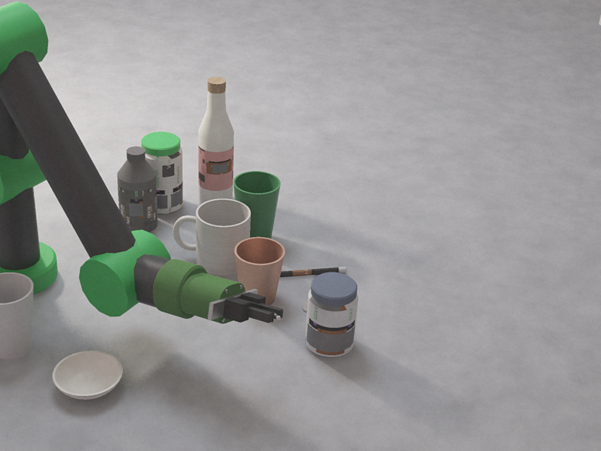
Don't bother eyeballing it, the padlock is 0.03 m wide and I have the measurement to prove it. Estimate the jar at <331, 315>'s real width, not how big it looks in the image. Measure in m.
about 0.07 m

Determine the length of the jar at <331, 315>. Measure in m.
about 0.12 m

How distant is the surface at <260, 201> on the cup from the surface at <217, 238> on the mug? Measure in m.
about 0.1 m

